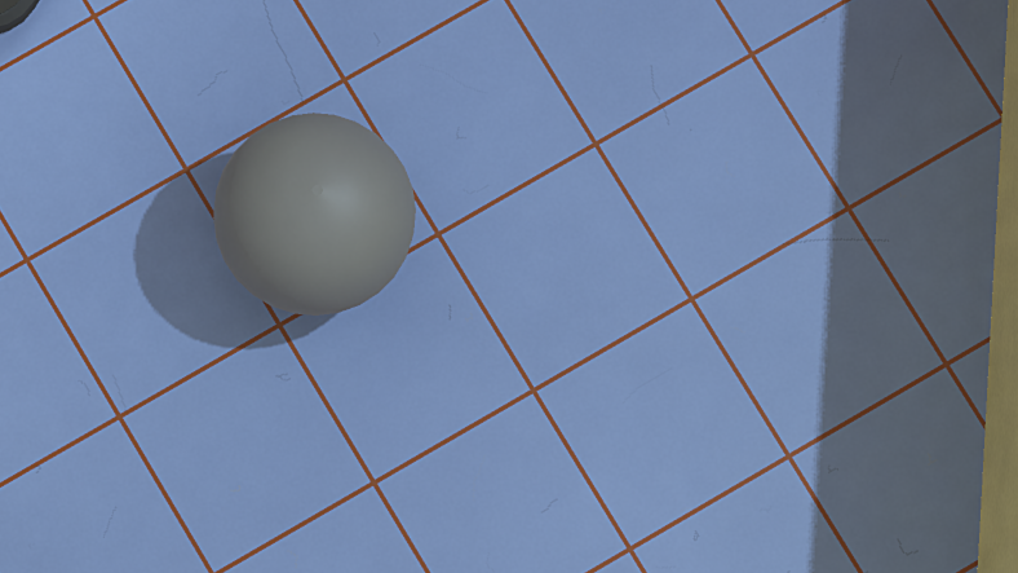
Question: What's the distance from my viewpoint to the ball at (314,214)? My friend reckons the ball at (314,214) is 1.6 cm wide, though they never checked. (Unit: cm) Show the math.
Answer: True size: about 3.7 cm
Endpoints: (215, 205), (413, 223)
Size in the image = sqrt((413 - 215)^2 + (223 - 205)^2) = 199 px
Focal length: about 4270 px
Distance = focal length * true size / size in the image = 4270 * 3.7 / 199 = 79.4 cm
